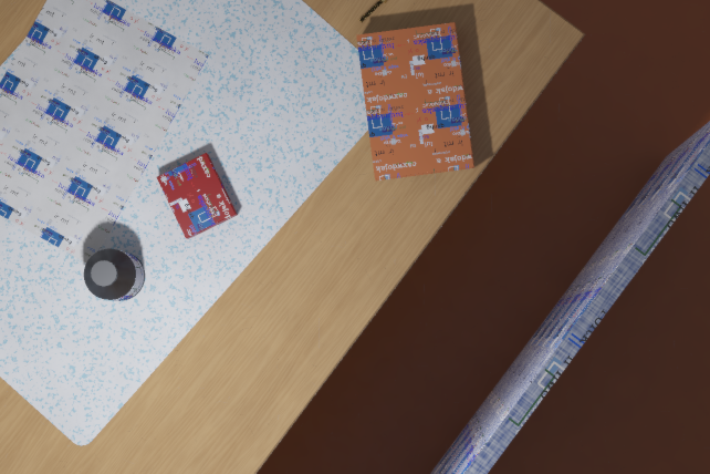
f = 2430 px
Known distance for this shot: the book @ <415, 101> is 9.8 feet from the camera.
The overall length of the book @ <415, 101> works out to 0.6 feet.
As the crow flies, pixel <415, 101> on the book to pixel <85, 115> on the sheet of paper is 1.3 feet.
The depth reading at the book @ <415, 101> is 9.8 feet.
